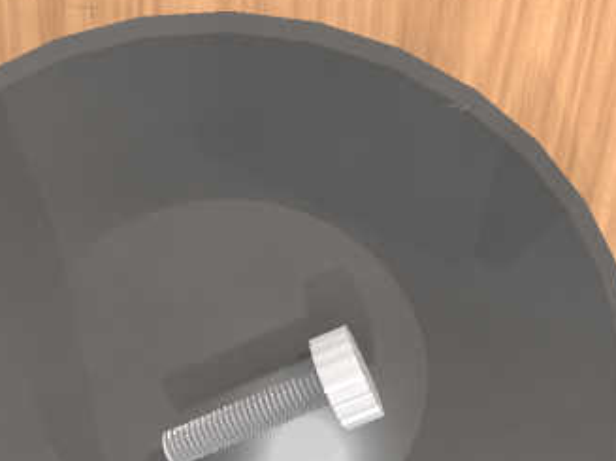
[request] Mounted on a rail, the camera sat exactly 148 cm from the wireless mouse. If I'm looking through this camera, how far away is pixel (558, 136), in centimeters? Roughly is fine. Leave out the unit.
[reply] 13
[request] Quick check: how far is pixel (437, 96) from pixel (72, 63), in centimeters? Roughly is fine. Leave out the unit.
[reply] 6
